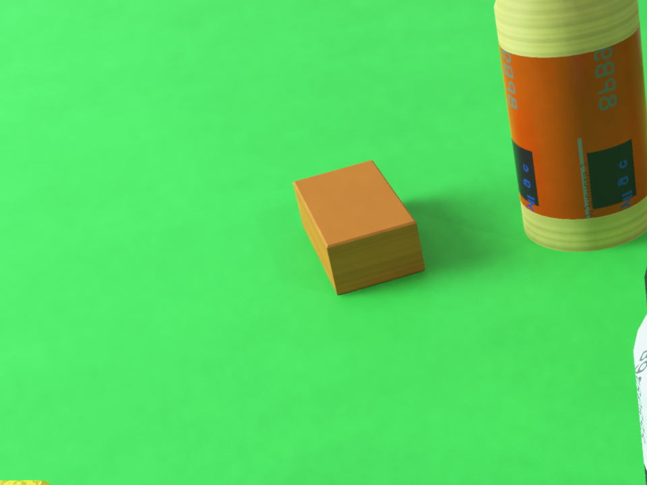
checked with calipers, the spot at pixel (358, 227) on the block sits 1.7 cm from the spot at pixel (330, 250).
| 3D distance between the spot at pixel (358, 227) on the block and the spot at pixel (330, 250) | 1.7 cm |
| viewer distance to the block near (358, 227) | 48.8 cm |
